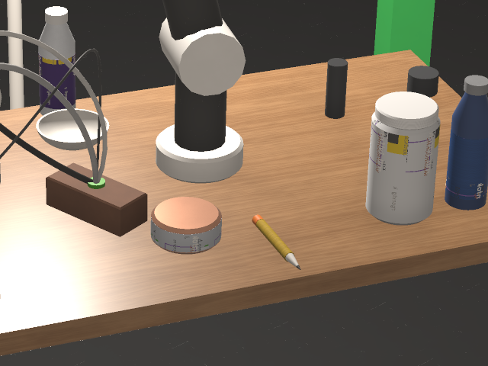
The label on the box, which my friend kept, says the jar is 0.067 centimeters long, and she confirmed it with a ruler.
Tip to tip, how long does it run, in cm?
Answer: 0.067 centimeters can't be right. It looks like about 16 centimeters.
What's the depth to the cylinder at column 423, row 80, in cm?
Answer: 276 centimeters
